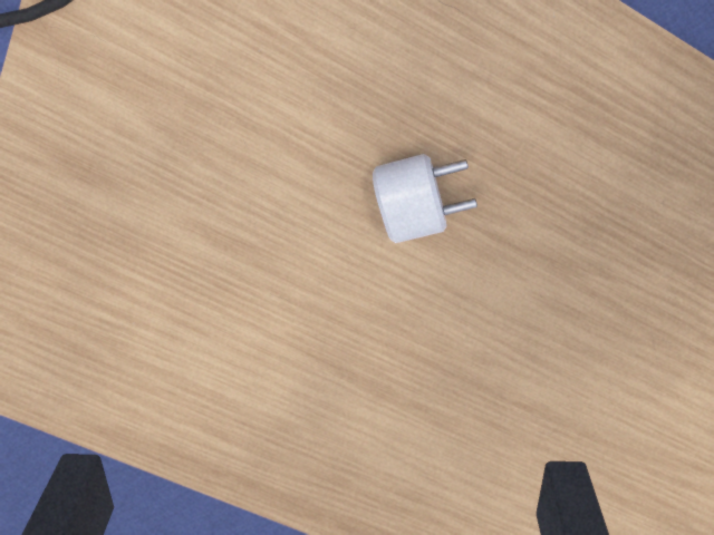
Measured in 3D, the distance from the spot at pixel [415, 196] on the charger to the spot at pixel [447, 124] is 0.037 m.
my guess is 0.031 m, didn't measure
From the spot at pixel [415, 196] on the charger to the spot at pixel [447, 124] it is 0.037 m.
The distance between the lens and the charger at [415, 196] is 0.297 m.
